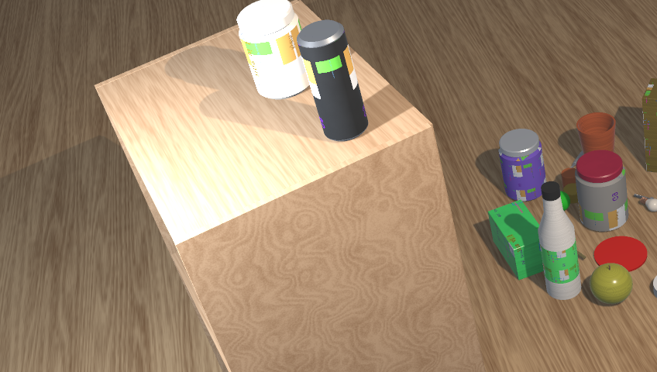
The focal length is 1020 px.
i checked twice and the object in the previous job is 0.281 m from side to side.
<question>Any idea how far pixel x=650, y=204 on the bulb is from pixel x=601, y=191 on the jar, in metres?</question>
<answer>0.127 m.</answer>
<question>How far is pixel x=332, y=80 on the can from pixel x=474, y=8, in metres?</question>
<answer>1.604 m.</answer>
